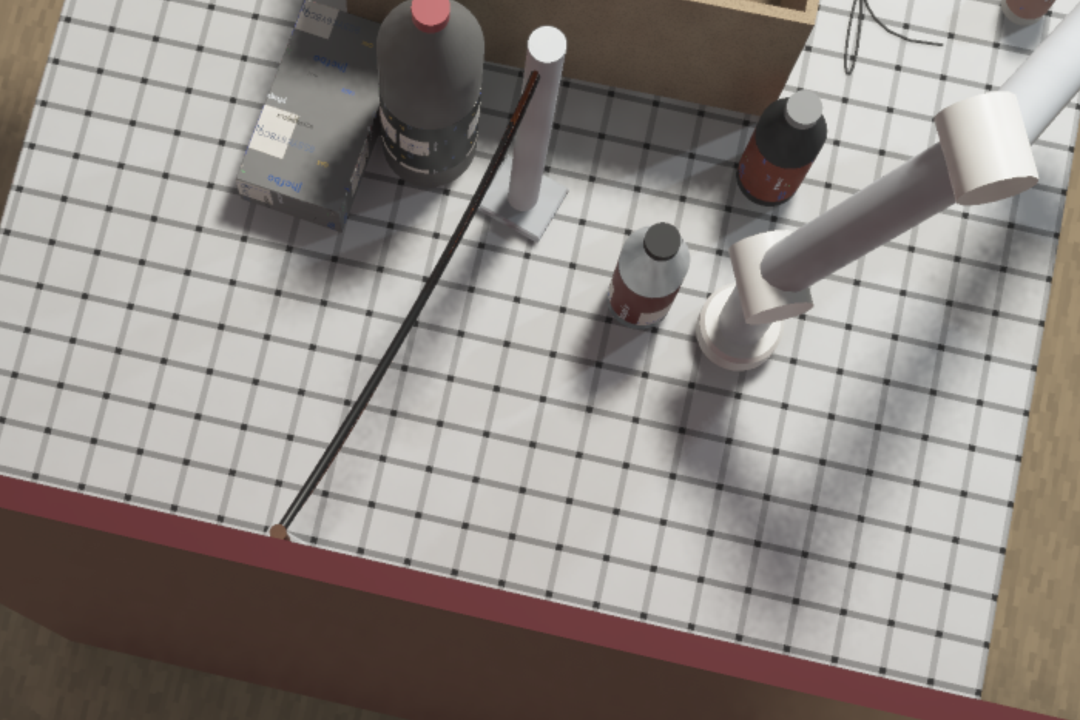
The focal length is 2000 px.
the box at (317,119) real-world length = 0.19 m
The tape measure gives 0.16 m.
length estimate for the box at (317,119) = 0.16 m
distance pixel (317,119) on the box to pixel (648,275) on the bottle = 0.29 m
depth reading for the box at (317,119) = 1.49 m
